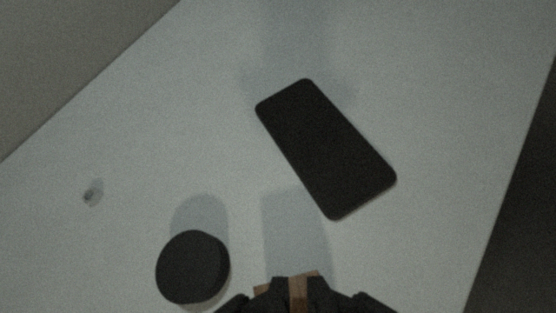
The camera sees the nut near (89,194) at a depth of 28.3cm.
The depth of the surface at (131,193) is 27.9cm.
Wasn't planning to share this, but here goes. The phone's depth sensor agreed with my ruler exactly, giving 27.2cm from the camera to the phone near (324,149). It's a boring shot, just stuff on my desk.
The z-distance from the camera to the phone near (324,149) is 27.2cm.
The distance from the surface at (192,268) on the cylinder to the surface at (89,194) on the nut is 17.6cm.
